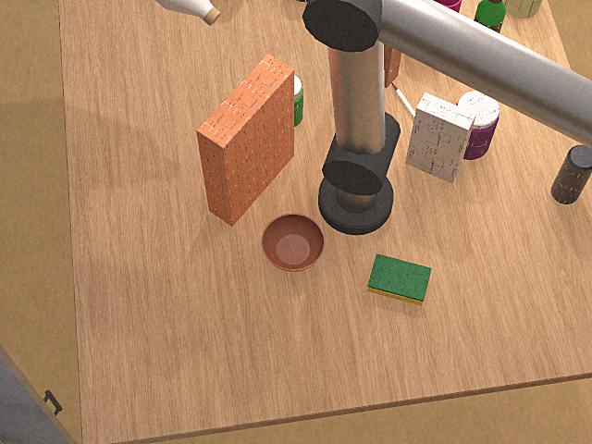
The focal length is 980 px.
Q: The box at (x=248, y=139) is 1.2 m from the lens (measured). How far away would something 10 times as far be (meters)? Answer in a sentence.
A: It works out to 12 m.
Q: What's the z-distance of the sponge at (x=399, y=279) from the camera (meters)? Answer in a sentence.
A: The depth is 1.28 m.
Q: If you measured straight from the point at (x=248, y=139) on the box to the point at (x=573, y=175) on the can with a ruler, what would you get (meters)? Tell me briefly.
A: Straight line: 0.43 m.
